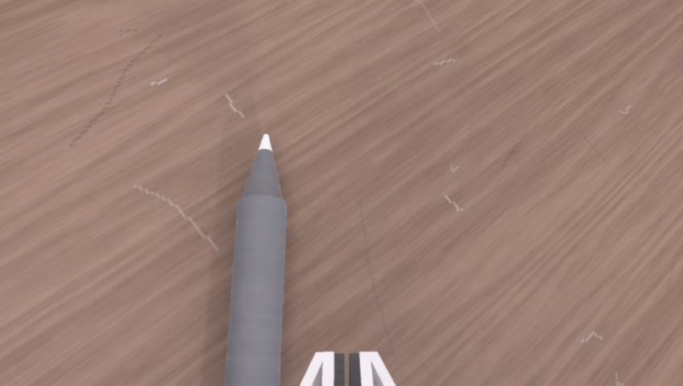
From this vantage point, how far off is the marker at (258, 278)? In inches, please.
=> 5.5 in
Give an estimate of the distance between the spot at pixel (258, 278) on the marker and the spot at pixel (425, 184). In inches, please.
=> 2.4 in
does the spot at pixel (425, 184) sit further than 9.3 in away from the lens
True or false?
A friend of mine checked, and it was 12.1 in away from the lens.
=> true
